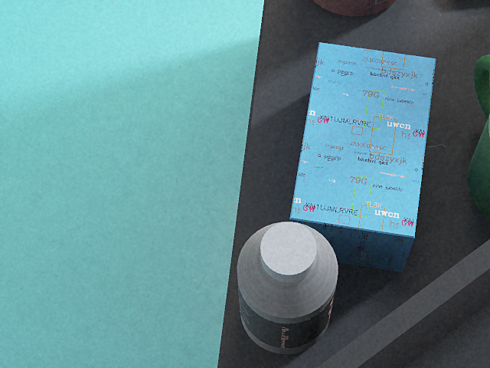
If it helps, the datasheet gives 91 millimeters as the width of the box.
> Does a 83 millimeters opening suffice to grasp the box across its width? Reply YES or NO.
NO
